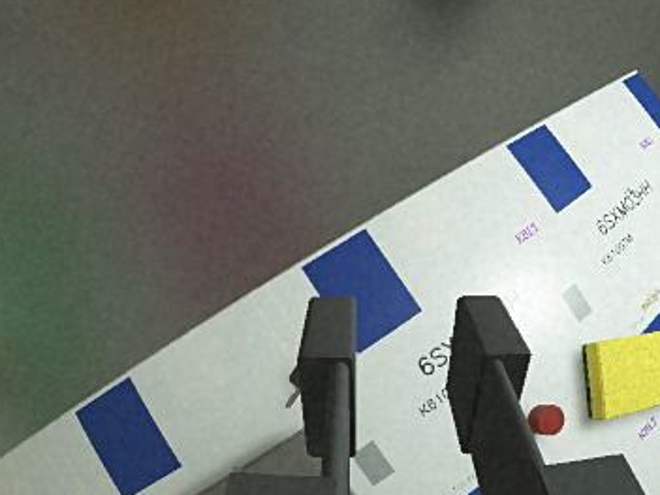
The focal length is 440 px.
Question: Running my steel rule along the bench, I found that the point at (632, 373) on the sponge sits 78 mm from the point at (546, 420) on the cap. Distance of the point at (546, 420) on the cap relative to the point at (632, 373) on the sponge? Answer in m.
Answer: 0.078 m

